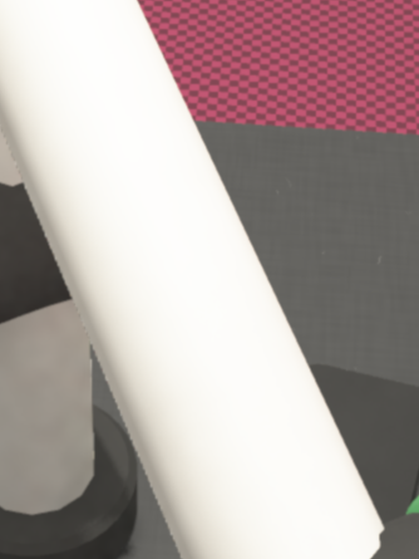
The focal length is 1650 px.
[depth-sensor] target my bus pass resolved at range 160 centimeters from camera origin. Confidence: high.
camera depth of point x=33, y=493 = 75 centimeters
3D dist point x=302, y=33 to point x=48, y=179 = 200 centimeters
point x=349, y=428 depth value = 84 centimeters
